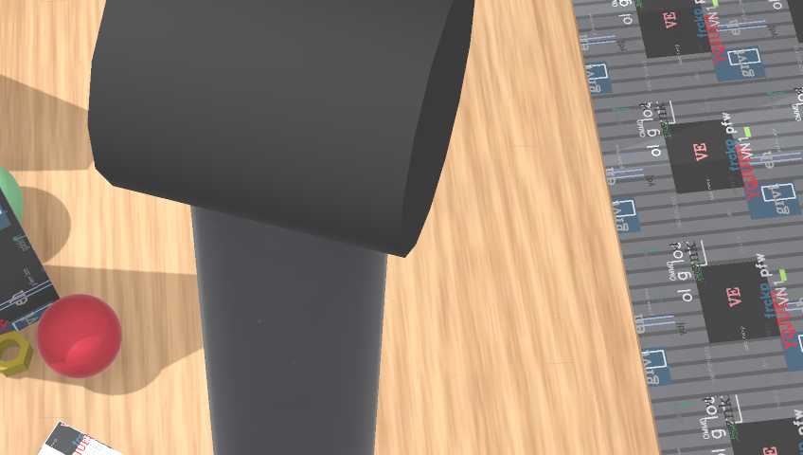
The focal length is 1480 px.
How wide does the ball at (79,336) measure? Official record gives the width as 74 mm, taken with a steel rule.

74 mm.

